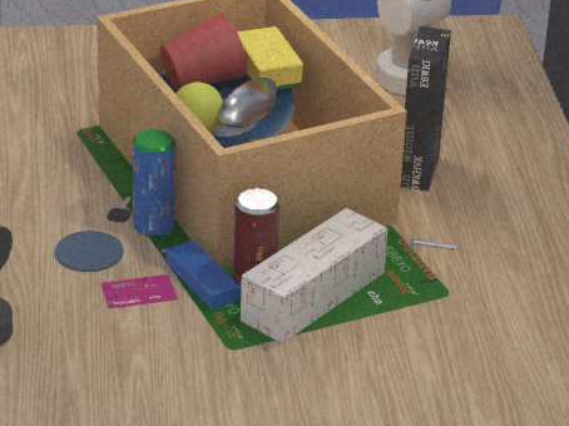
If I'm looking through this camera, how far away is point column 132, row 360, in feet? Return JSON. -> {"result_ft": 7.7}
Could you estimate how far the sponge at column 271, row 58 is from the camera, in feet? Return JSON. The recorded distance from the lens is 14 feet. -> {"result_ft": 14}
